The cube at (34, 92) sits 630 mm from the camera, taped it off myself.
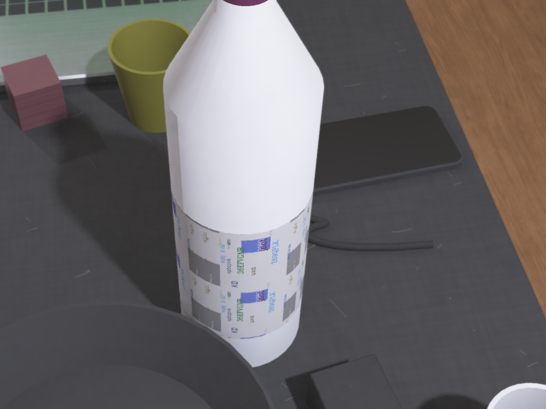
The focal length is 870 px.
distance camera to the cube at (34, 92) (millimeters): 630
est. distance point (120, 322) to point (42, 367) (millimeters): 53
